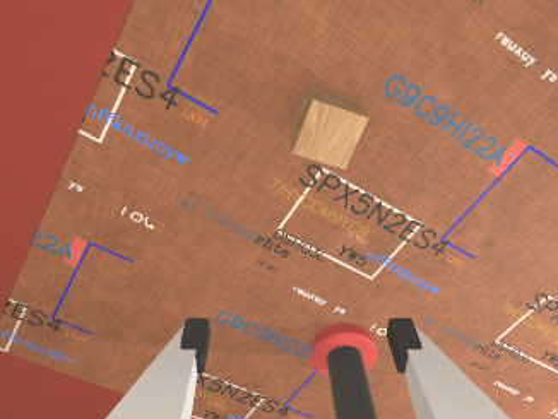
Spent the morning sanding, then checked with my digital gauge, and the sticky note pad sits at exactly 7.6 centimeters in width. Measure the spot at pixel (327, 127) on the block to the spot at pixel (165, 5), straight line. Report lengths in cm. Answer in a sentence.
The distance is about 18.2 centimeters.
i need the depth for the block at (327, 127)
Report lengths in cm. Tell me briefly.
Somewhere near 40.8 centimeters.
